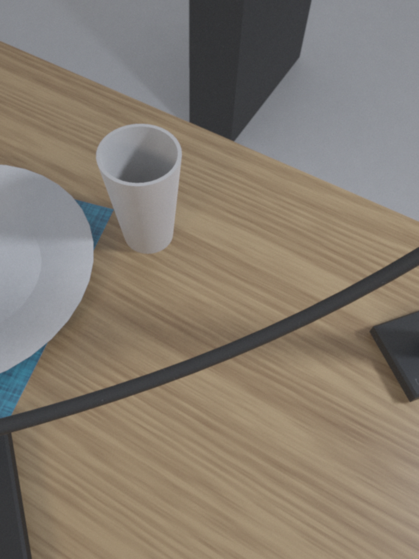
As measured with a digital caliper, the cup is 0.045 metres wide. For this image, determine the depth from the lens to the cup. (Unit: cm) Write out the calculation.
Physical span ≈ 4.5 cm, as given
Edges: (111, 199), (179, 174)
Apparent span = √((179 − 111)² + (199 − 174)²) = 72 px
Focal length ≈ 500 px
Distance from the camera = focal length × physical span / apparent span = 500 × 4.5 / 72 = 31.2 cm
